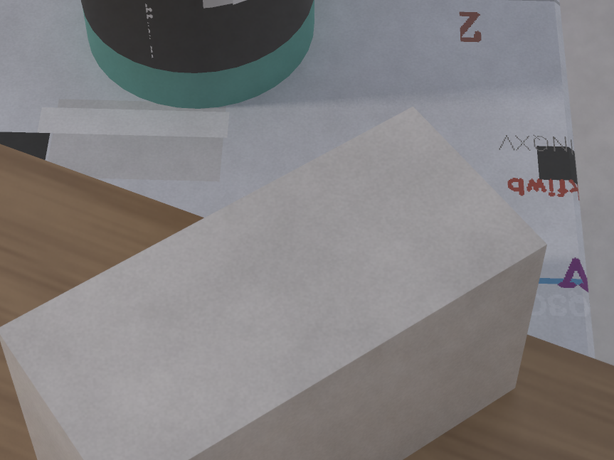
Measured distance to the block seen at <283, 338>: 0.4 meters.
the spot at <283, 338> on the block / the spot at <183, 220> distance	0.135 meters
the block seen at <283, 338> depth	0.4 meters
